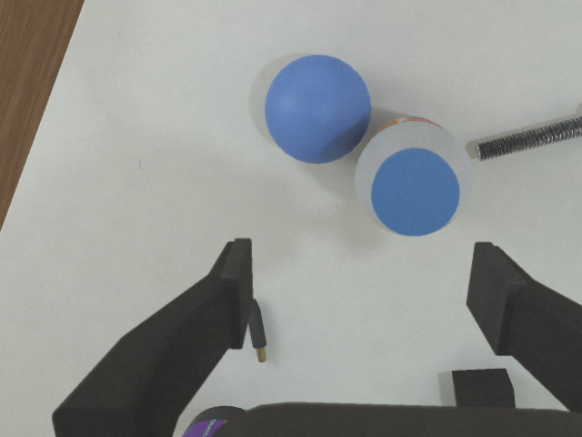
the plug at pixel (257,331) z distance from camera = 0.3 m
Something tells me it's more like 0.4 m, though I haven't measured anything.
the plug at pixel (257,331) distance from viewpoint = 0.3 m
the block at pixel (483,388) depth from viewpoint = 0.27 m
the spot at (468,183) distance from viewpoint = 0.19 m
